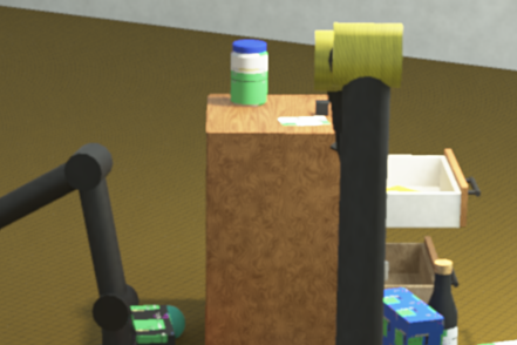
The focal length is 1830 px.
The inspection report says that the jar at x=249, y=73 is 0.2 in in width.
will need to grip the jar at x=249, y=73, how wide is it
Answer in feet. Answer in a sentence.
About 0.2 feet, going by the photo. Is 0.2 in a typo?
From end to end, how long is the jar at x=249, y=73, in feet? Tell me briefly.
About 0.4 feet.
